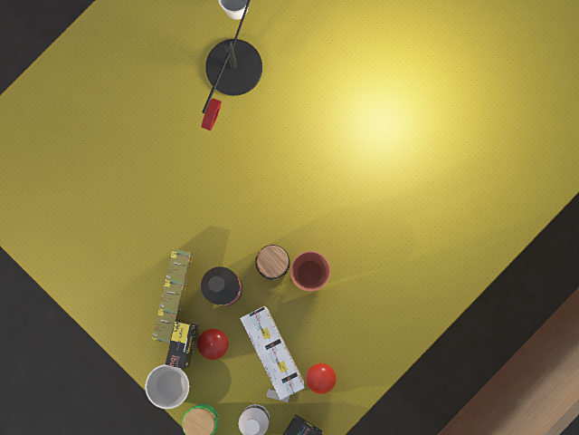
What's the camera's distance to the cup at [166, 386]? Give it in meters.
roughly 2.78m
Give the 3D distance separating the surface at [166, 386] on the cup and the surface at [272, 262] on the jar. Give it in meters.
roughly 0.35m
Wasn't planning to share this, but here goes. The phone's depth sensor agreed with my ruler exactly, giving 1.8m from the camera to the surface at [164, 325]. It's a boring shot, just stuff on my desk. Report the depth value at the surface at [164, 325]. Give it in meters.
1.8m
